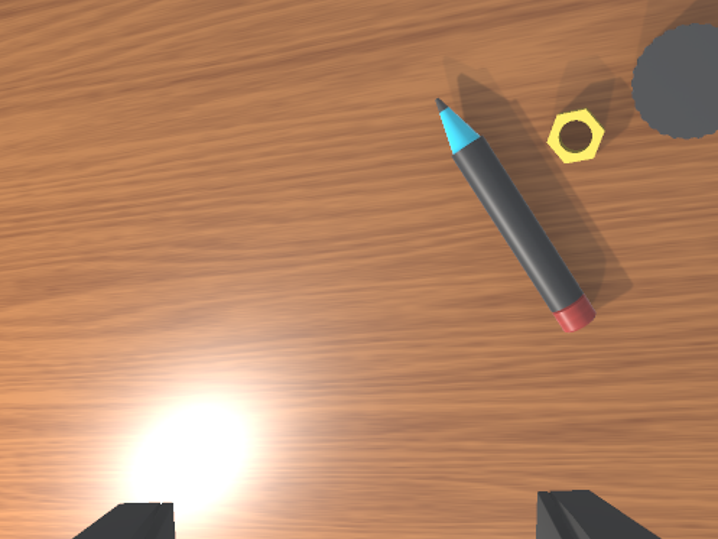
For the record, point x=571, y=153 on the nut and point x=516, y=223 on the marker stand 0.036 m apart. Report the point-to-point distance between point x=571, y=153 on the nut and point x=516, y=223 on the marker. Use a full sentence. As the crow flies, point x=571, y=153 on the nut to point x=516, y=223 on the marker is 0.036 m.
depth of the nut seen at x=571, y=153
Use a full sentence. The distance from the camera to the nut seen at x=571, y=153 is 0.315 m.
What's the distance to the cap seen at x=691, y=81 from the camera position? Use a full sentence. The scene depth at the cap seen at x=691, y=81 is 0.291 m.
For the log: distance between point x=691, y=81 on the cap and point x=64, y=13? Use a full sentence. Going straight from point x=691, y=81 on the cap to point x=64, y=13 covers 0.292 m.
